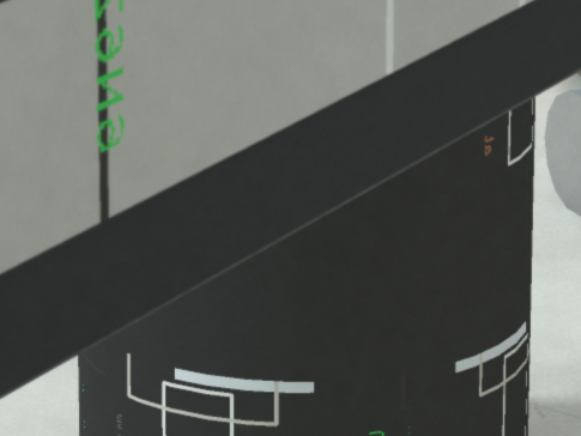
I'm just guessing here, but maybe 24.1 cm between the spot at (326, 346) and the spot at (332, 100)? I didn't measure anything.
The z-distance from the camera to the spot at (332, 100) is 34.6 cm.
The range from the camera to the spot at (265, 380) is 58.3 cm.
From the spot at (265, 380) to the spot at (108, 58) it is 27.7 cm.
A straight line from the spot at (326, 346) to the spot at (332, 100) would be 23.7 cm long.
